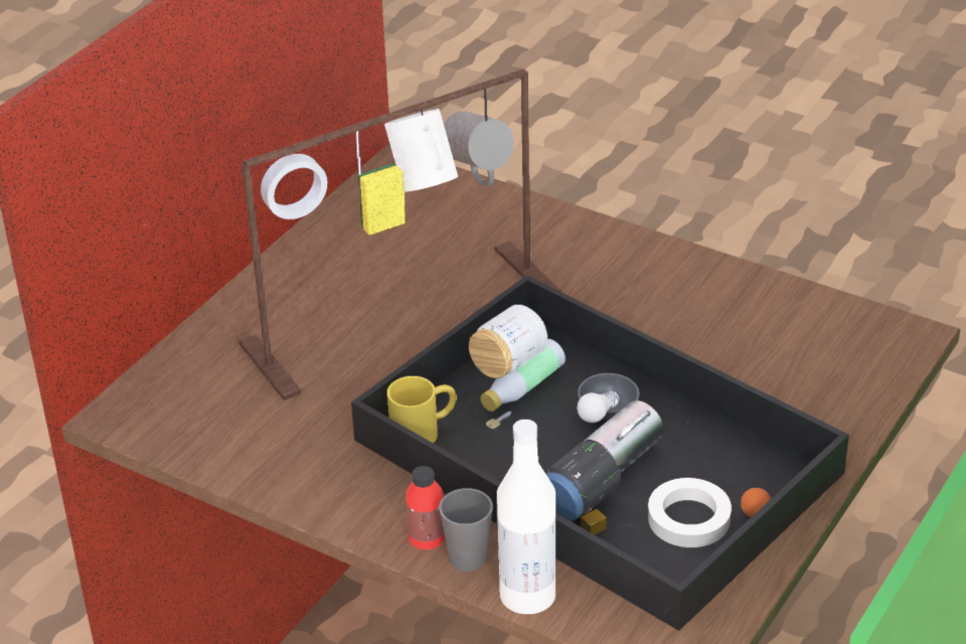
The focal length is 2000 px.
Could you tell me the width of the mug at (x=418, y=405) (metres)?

For the mug at (x=418, y=405), the width is 0.1 m.

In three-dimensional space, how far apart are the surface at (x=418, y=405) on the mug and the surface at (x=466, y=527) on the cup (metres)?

The straight-line distance between the surface at (x=418, y=405) on the mug and the surface at (x=466, y=527) on the cup is 0.3 m.

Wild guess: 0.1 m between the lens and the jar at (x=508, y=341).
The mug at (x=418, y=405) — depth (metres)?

The distance between the lens and the mug at (x=418, y=405) is 2.9 m.

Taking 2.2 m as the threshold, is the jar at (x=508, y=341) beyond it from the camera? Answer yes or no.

yes

